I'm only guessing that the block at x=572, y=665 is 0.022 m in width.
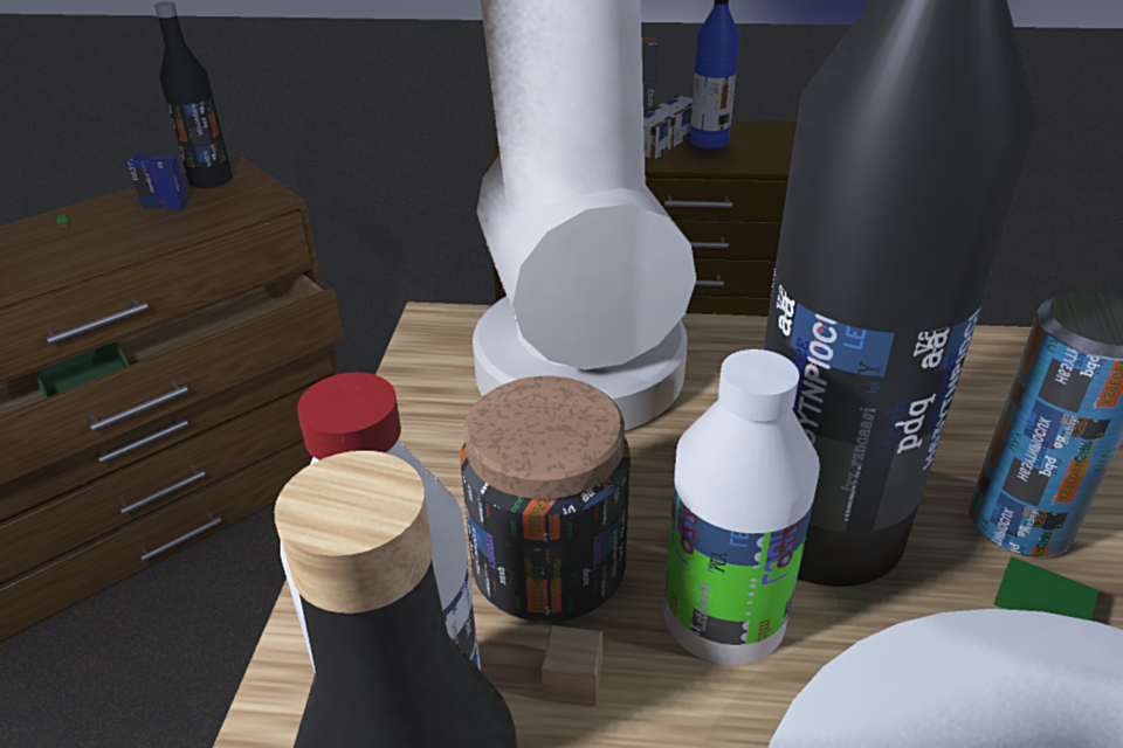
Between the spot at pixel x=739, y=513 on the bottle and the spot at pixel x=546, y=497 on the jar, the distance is 0.082 m.
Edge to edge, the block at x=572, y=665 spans 0.026 m.
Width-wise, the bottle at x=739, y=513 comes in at 0.056 m.
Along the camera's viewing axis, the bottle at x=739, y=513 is 0.361 m out.
